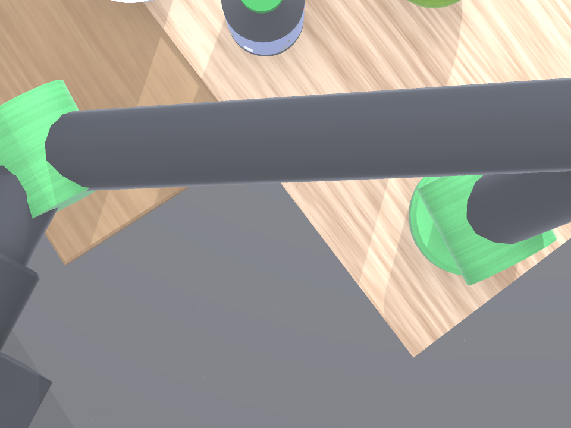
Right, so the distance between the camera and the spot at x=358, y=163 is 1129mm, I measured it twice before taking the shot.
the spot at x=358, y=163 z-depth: 1129mm
